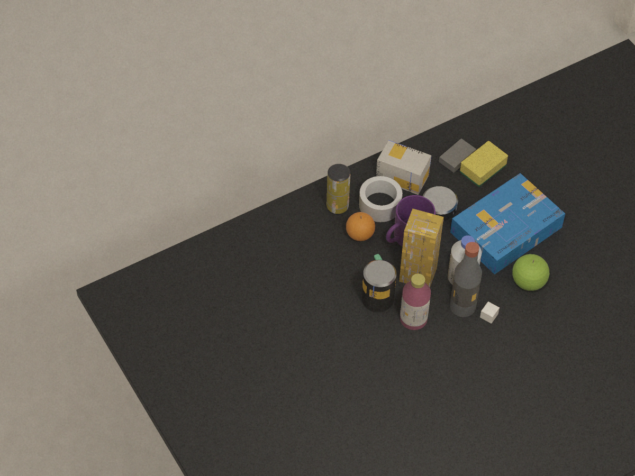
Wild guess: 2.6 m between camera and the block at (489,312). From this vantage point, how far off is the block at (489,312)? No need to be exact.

approx. 3.5 m

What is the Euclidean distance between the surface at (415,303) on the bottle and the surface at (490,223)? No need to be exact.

approx. 0.3 m

